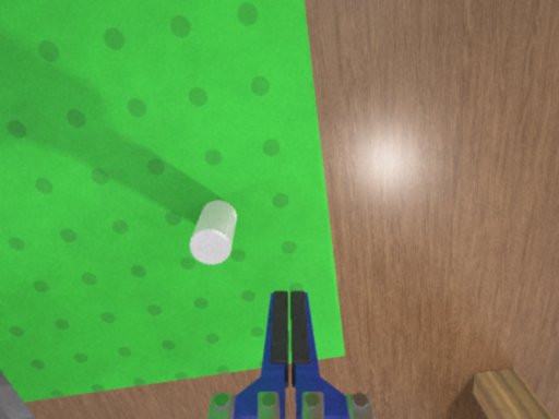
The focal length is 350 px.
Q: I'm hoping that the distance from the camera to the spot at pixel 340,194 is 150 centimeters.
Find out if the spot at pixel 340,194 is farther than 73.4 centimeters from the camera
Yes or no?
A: Yes
